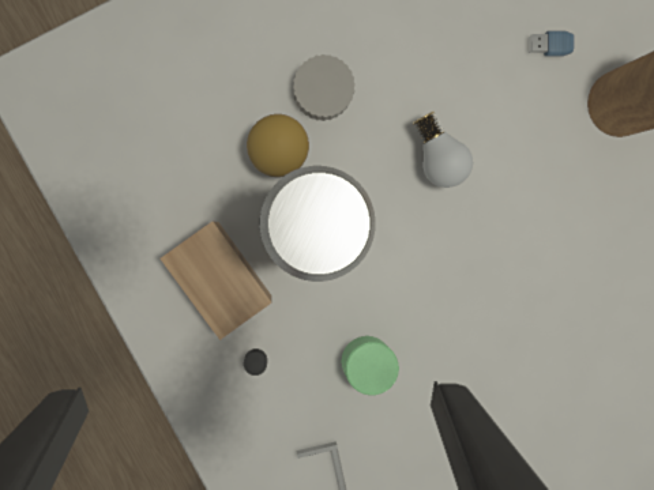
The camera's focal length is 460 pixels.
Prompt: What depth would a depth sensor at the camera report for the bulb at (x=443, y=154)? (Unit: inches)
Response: 12.6 inches

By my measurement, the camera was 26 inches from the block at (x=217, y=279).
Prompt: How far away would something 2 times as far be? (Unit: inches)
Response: 52 inches

